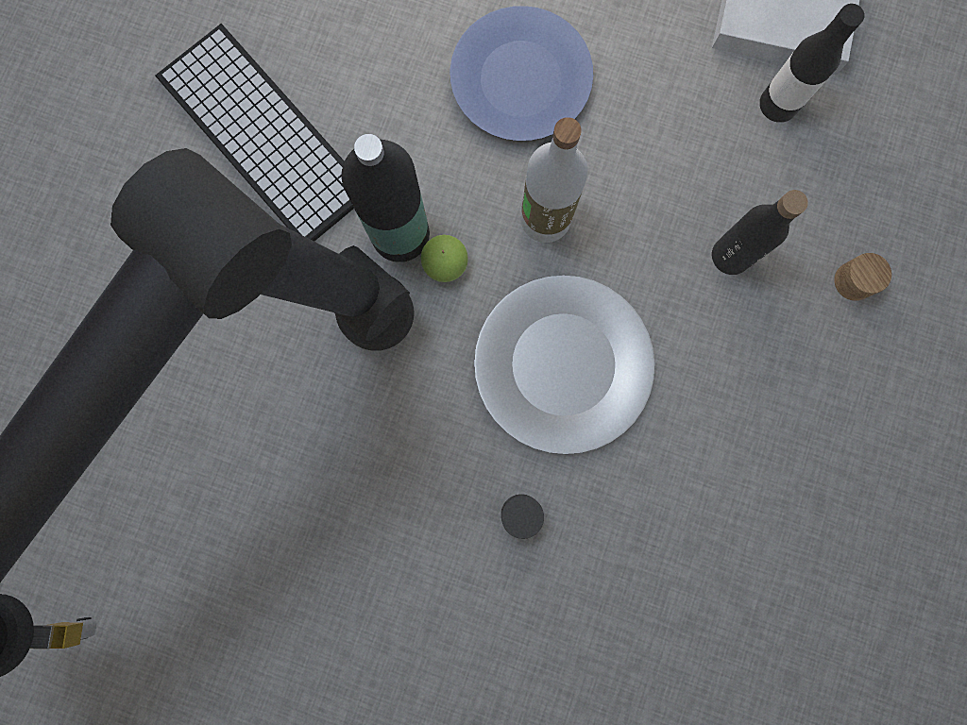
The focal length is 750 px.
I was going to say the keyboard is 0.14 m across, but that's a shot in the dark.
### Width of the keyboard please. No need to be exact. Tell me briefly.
Around 0.13 m across.

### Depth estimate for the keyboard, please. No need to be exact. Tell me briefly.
1.13 m from the camera.

